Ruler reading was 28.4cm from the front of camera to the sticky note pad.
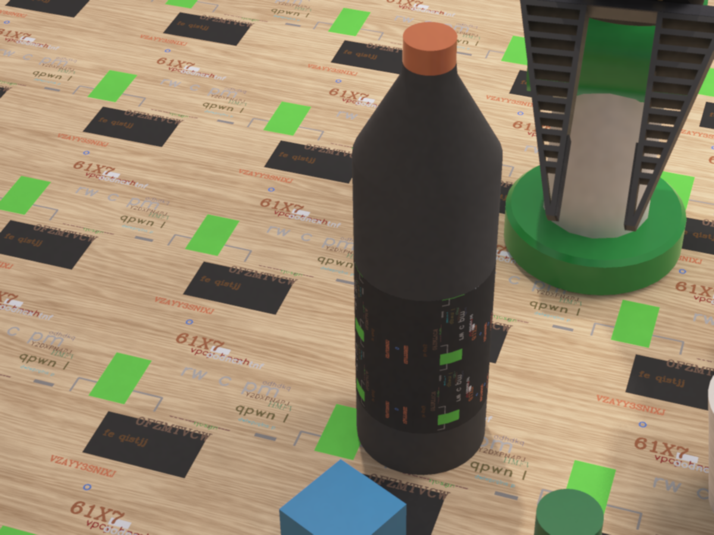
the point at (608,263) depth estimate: 109.3cm.
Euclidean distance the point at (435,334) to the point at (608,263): 24.2cm.
